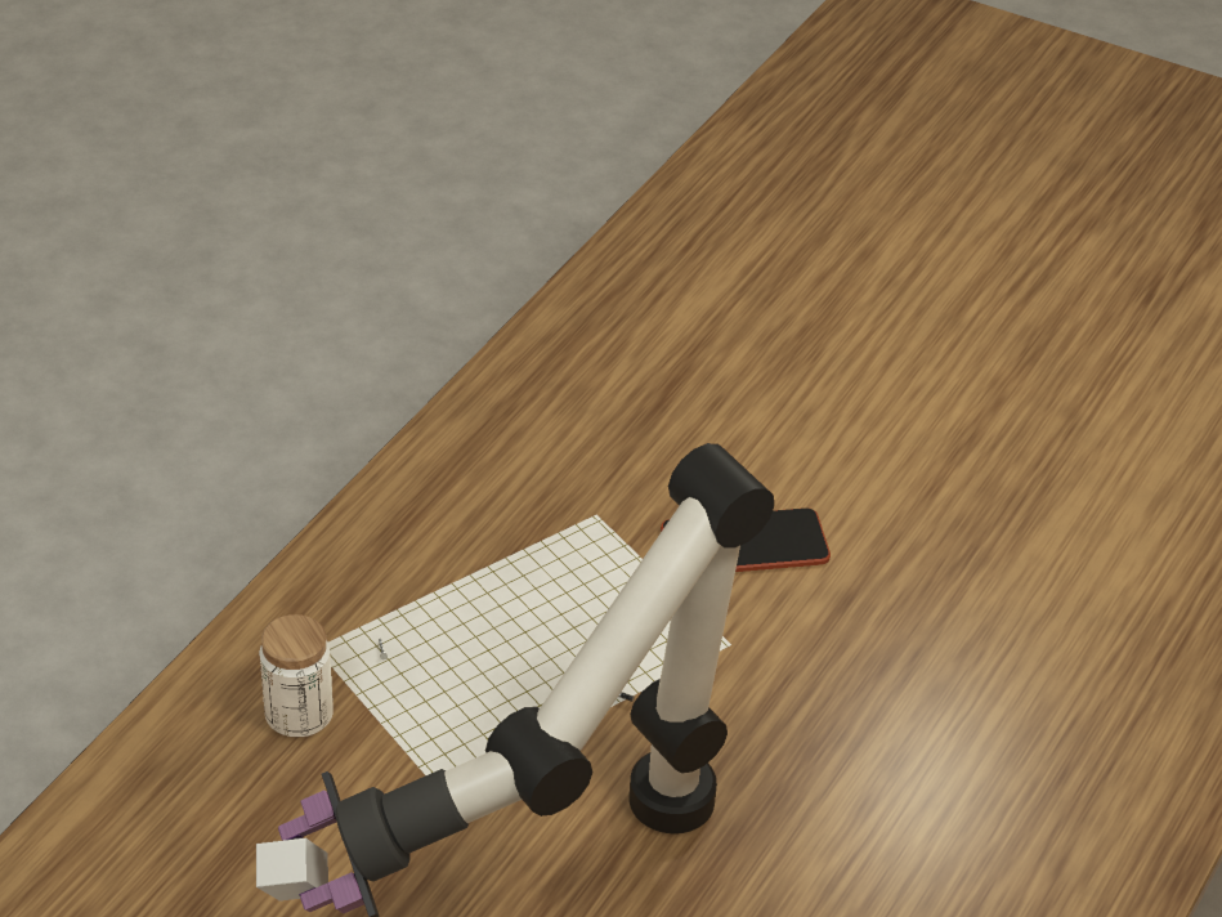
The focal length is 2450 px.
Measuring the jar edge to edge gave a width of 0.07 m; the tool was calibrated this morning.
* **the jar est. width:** 0.07 m
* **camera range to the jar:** 2.51 m
